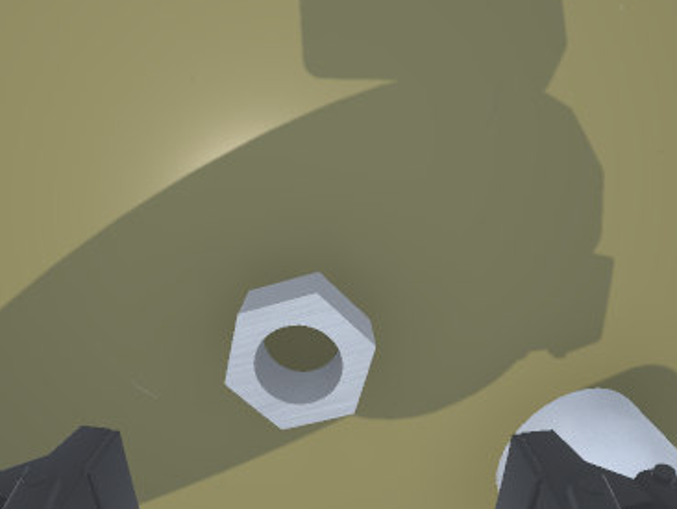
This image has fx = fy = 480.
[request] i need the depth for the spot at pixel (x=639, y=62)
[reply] Approx. 13 centimeters
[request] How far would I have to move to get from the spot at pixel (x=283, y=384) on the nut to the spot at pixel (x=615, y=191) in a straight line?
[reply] Approx. 12.4 centimeters
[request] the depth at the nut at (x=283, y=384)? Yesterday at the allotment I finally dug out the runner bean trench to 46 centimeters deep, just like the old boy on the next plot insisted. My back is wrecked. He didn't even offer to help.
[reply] Approx. 14.2 centimeters
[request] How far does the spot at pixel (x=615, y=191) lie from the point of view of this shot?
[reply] Approx. 14 centimeters
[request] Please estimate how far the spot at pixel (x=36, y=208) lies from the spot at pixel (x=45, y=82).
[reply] Approx. 4.2 centimeters
